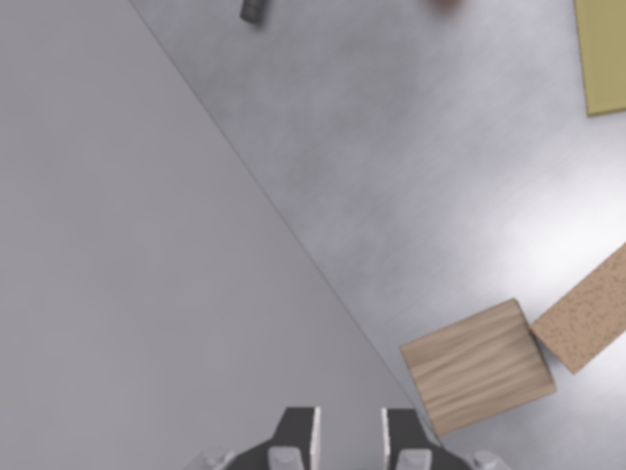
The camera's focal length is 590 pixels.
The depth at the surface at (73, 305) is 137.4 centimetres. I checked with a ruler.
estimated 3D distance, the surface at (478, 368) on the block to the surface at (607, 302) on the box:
8.5 centimetres
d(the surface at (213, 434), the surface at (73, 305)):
44.7 centimetres
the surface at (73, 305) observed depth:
137.4 centimetres
